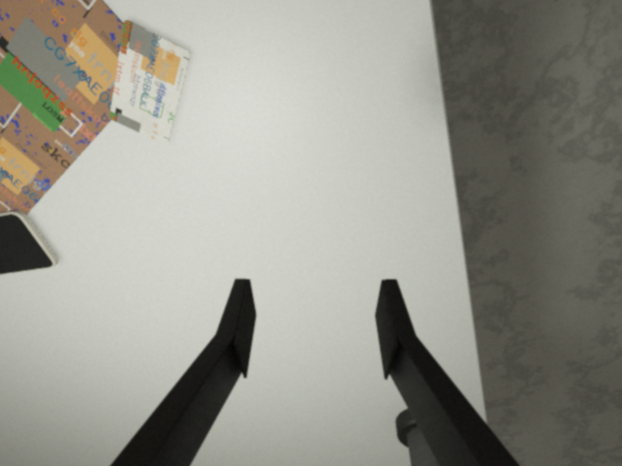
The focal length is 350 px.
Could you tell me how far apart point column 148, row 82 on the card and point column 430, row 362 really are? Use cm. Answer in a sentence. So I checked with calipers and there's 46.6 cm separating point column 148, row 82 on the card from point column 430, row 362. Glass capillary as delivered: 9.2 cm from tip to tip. You said it's 46.6cm.
